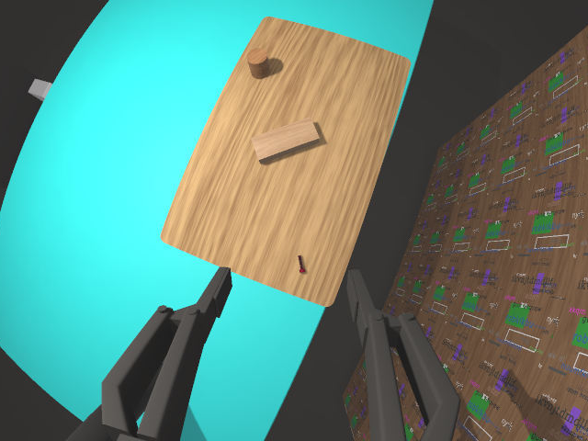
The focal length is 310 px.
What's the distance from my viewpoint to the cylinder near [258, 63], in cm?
45.8 centimeters
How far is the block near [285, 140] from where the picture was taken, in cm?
47.1 centimeters
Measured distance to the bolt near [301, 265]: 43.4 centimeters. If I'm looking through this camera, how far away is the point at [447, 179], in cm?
99.8 centimeters
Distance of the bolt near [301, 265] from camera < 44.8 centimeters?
yes
